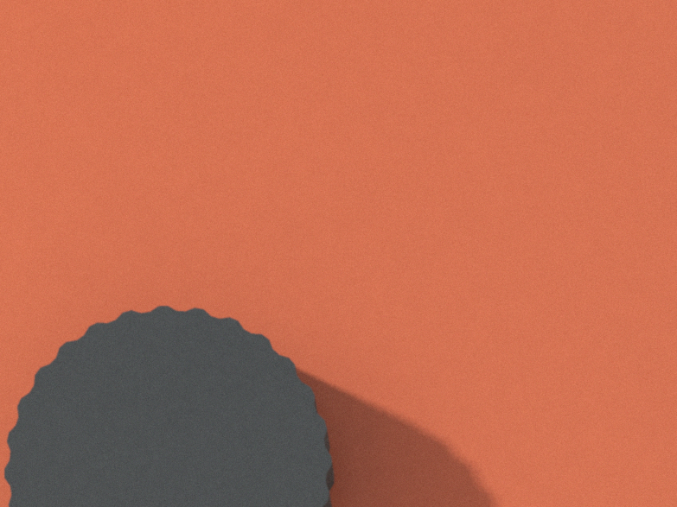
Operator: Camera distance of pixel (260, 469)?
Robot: 19.9 in.
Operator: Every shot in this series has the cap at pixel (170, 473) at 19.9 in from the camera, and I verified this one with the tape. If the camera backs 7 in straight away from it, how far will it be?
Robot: 26.9 in.
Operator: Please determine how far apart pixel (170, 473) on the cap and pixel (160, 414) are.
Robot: 0.3 in.
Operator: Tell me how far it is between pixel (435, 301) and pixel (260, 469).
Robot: 1.4 in.
